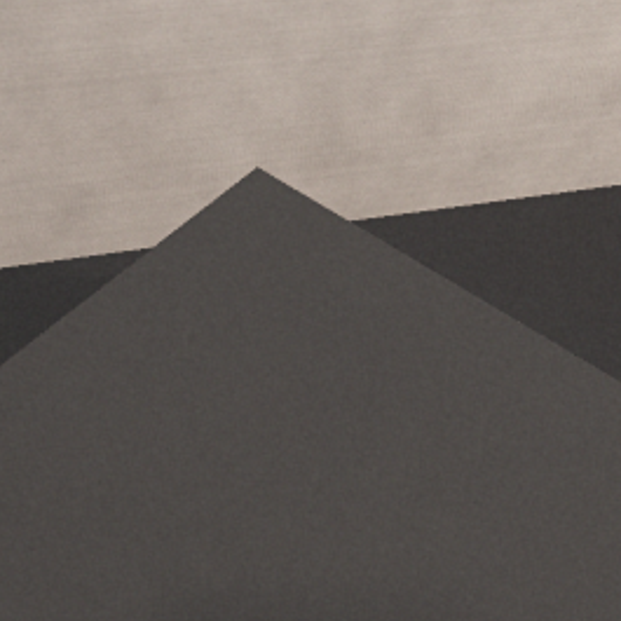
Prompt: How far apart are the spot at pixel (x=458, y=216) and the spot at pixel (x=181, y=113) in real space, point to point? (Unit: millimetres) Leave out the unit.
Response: 417

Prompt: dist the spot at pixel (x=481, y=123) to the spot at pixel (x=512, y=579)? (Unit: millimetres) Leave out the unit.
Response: 642

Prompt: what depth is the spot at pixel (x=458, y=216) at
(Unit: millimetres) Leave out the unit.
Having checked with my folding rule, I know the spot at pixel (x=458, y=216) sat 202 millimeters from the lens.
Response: 202

